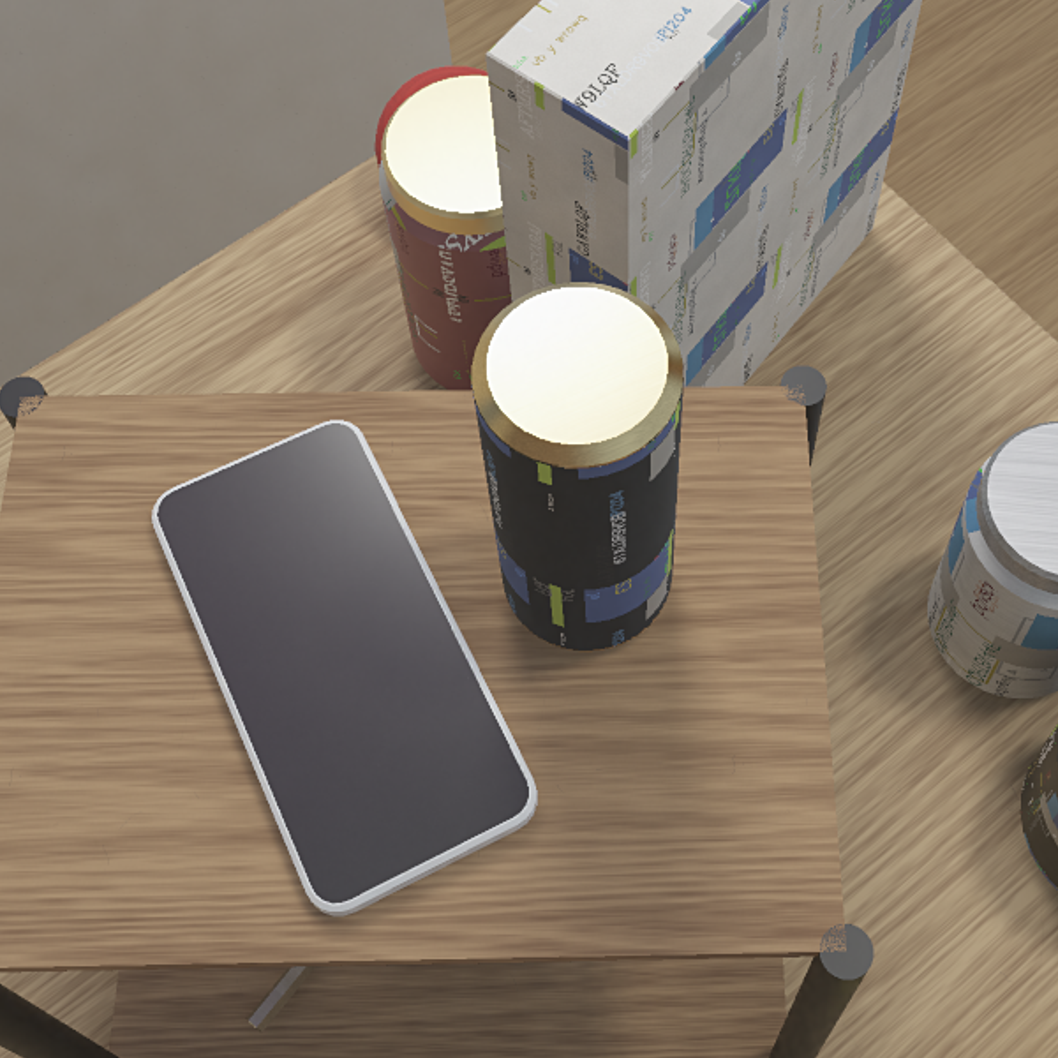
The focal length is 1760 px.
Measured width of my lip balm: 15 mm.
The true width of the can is 50 mm.
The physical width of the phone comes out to 70 mm.
